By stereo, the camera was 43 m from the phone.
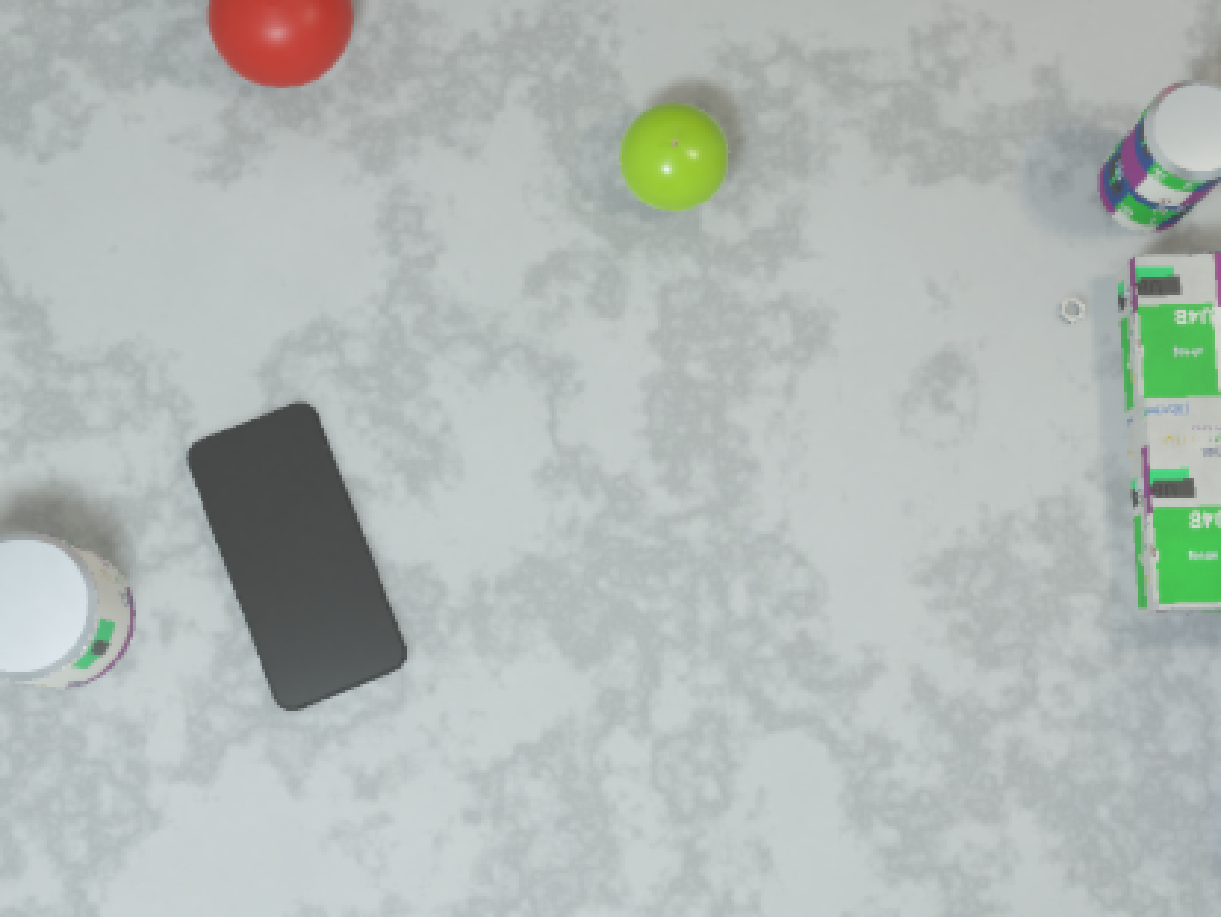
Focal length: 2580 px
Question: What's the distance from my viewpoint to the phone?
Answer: 43 m can't be right. It looks like about 1.38 m.

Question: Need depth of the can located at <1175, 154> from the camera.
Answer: Depth: 1.29 m.

